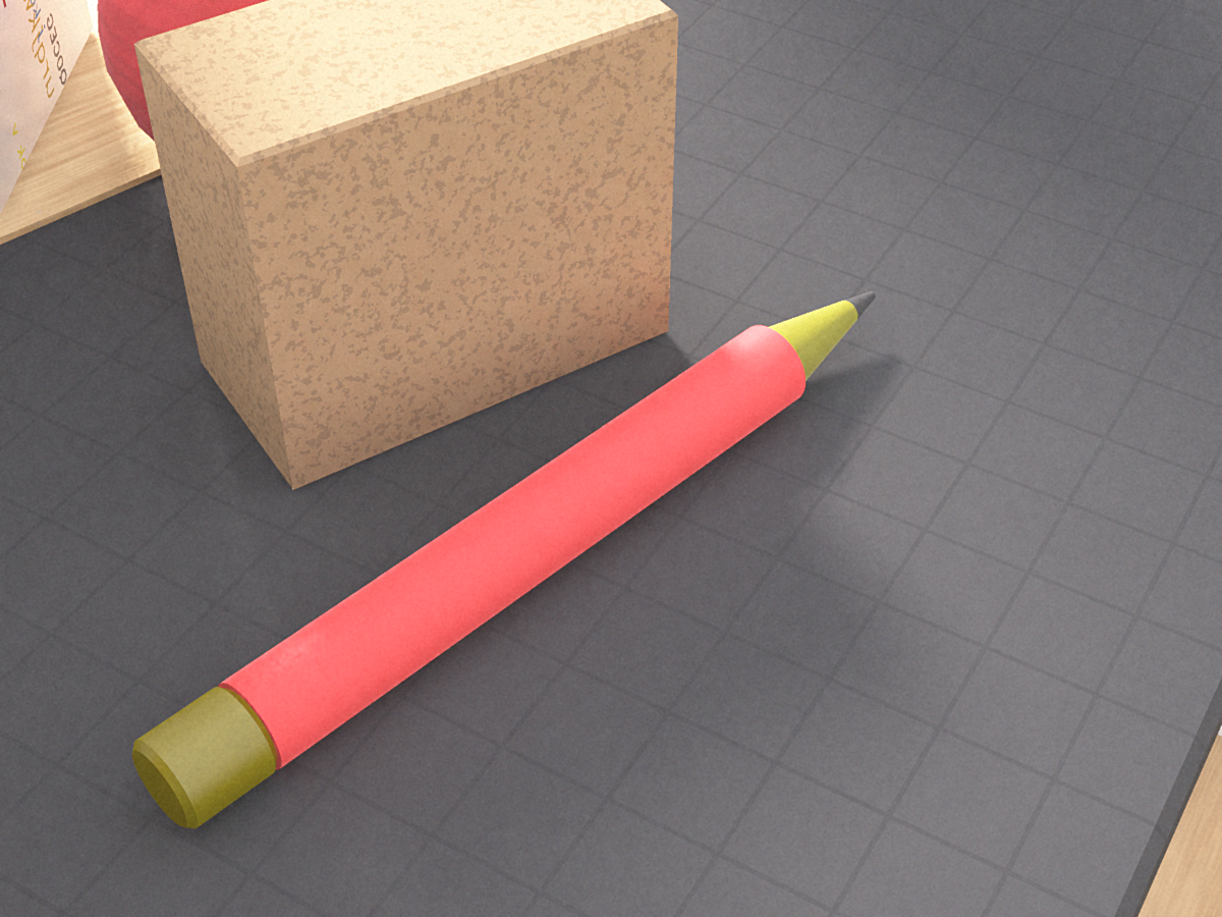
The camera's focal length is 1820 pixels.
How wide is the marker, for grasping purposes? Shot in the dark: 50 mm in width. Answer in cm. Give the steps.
Distance ≈ 26.5 cm
Edges: (486, 505), (538, 583)
Apparent size = sqrt((538 - 486)^2 + (583 - 505)^2) = 94 px
Actual size = distance * apparent size / focal length = 26.5 * 94 / 1820 = 1.4 cm
